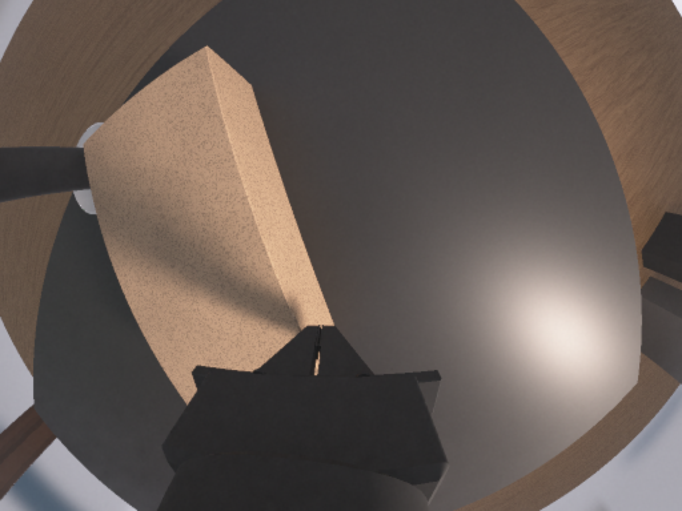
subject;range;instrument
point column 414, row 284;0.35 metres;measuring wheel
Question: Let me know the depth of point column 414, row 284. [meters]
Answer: 0.35 metres

